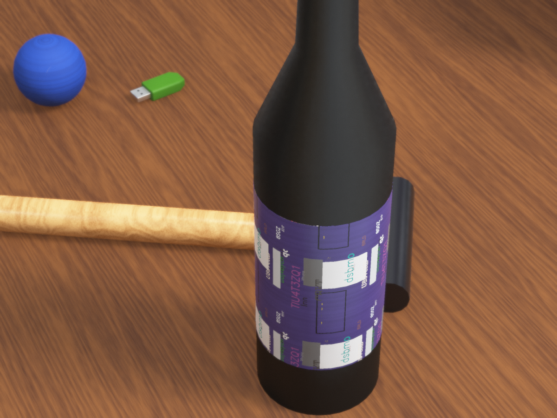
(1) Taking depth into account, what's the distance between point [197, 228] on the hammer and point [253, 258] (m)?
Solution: About 0.044 m, straight-line.
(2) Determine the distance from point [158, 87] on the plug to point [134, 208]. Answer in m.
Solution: Approximately 0.169 m.
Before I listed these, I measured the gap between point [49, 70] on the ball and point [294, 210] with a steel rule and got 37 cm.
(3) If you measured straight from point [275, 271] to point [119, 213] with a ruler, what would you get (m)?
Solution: It comes to 0.2 m.
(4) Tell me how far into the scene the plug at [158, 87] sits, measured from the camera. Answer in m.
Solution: The depth is 0.992 m.
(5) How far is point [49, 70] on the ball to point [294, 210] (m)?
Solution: It comes to 0.37 m.
